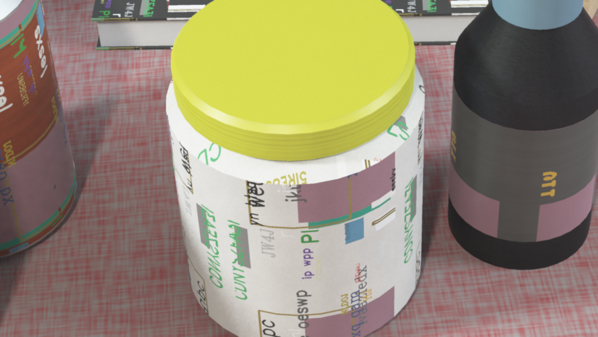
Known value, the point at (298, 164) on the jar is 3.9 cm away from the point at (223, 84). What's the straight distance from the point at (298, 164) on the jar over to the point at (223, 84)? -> 3.9 cm
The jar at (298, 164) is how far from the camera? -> Approximately 51 cm
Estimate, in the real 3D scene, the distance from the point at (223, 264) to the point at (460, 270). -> Approximately 11.1 cm
